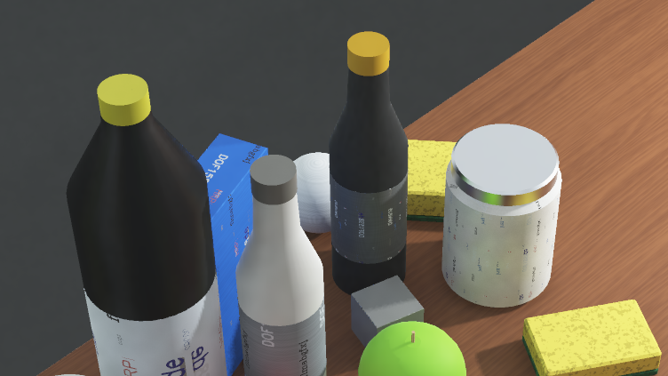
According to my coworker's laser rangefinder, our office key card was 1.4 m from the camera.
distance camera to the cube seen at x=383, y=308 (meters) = 1.132
